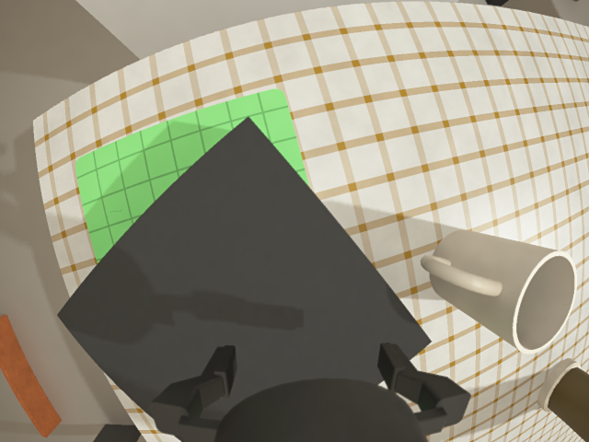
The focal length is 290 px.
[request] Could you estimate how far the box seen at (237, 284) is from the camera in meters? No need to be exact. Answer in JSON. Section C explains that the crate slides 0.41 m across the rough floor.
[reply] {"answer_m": 0.17}
